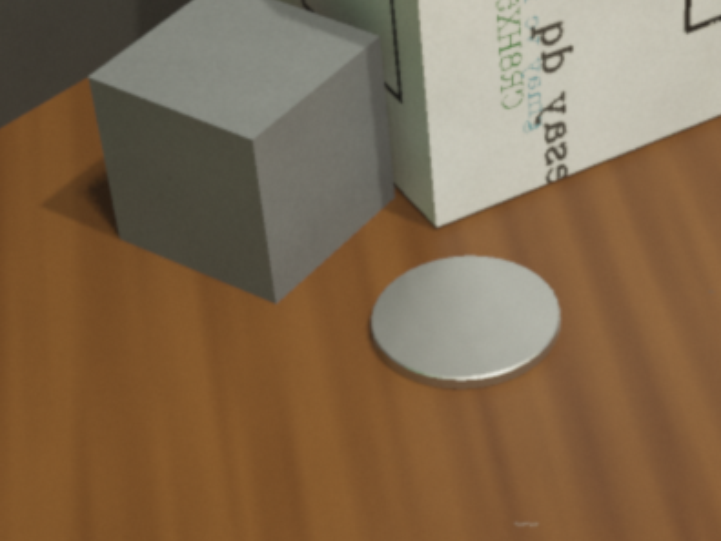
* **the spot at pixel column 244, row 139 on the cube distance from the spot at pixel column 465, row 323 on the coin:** 3.8 centimetres
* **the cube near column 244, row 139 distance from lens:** 29.4 centimetres
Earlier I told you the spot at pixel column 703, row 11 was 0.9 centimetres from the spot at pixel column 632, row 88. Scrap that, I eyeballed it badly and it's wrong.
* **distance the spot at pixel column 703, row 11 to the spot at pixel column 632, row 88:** 1.5 centimetres
